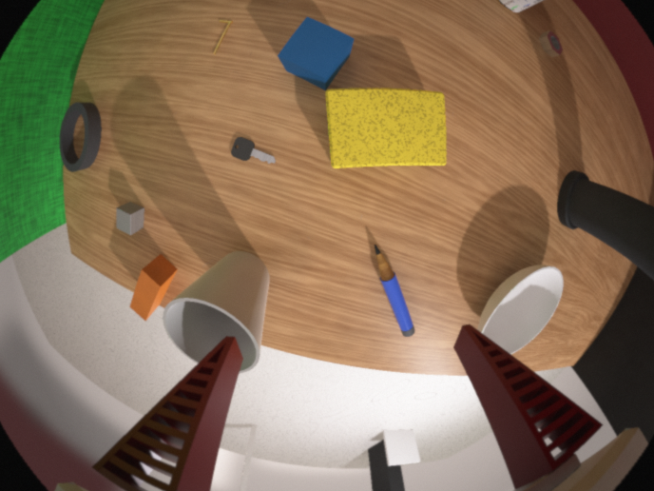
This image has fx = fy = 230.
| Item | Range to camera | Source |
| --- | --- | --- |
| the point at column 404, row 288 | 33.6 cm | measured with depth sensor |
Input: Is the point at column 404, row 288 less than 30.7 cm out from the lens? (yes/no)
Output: no
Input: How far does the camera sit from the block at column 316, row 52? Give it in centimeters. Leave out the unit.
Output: 16.7
